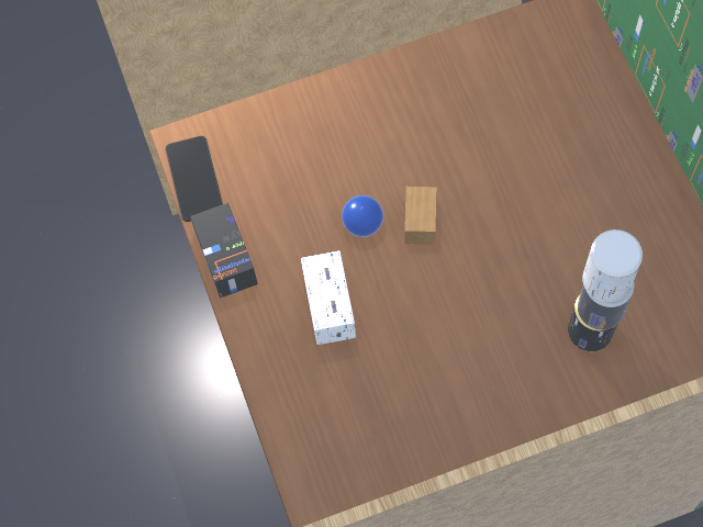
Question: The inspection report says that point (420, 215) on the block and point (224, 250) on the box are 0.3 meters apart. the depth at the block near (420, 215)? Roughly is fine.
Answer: 2.2 meters

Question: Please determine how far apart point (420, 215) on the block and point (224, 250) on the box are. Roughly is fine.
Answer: 0.3 meters

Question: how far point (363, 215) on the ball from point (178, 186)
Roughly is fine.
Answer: 0.3 meters

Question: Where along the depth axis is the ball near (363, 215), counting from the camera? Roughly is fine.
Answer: 2.2 meters

